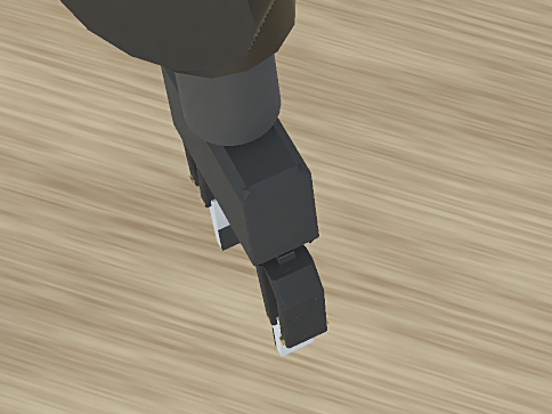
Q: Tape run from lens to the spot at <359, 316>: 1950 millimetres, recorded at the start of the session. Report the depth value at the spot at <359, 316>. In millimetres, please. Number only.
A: 1950
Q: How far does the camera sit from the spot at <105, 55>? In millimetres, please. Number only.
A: 2111
